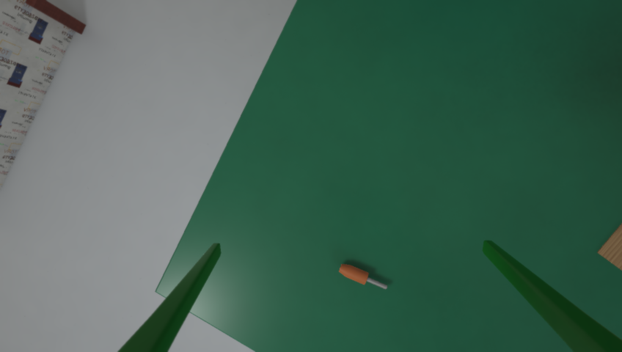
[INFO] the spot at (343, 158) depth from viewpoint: 11.4 inches
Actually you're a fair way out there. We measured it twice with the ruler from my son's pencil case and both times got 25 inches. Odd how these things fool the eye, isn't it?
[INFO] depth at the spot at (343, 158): 25 inches
